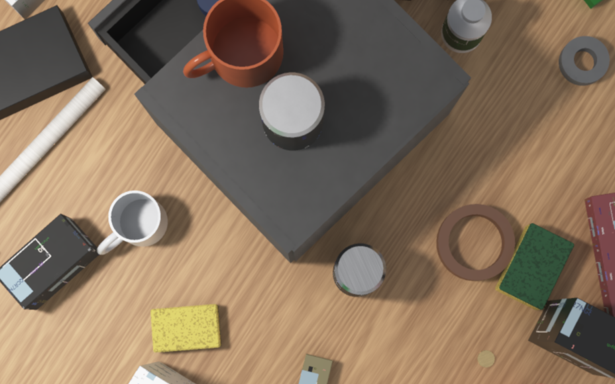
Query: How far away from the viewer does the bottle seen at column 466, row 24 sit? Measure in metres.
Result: 1.58 metres
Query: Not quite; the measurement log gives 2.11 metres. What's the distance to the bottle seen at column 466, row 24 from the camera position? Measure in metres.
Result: 2.11 metres
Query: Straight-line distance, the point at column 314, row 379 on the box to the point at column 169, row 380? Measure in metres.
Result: 0.29 metres
